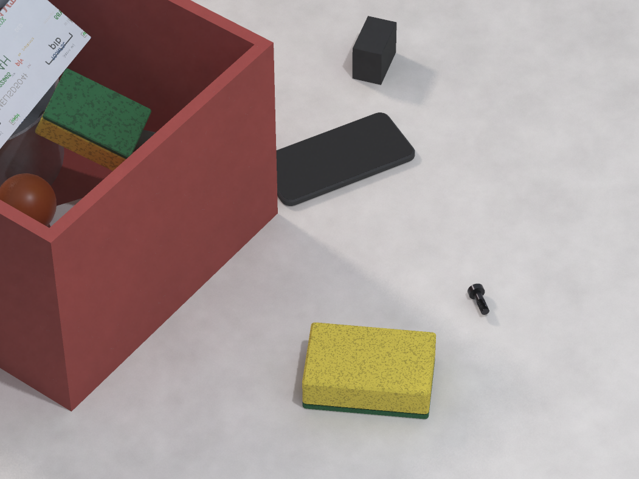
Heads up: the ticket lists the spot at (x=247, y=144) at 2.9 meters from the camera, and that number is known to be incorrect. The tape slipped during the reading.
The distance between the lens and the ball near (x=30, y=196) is 2.3 meters.
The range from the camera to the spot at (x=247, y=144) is 2.28 meters.
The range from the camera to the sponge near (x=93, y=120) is 2.26 meters.
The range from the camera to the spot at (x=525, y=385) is 2.25 meters.
